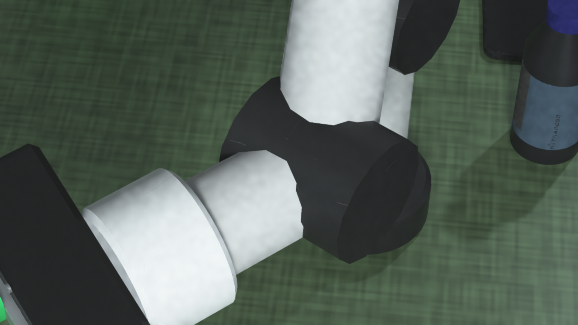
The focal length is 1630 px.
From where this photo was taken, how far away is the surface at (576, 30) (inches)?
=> 42 inches.
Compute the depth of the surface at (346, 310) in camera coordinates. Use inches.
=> 41 inches.
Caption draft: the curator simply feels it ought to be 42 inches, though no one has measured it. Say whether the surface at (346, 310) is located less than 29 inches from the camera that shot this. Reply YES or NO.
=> NO.
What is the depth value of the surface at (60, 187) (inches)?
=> 31 inches.
